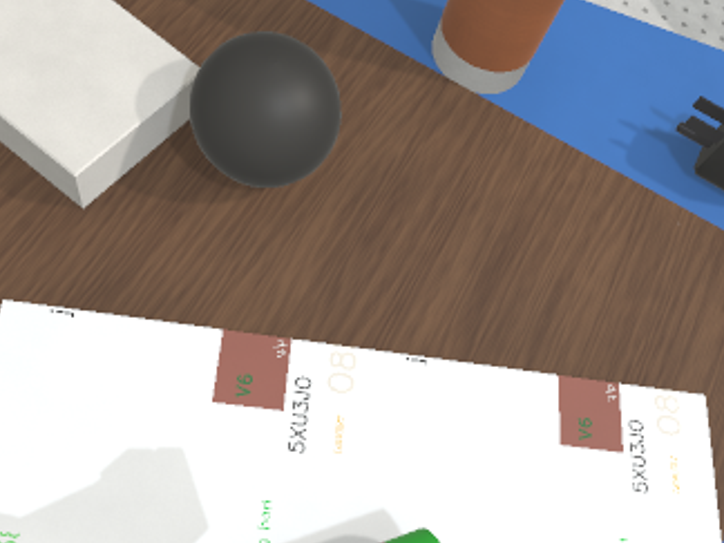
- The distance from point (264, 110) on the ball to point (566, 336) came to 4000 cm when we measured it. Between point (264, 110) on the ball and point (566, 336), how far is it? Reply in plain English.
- About 14.7 cm, going by the photo. Is 4000 cm a typo?
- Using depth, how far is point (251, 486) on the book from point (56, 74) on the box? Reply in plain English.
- About 17 cm apart.
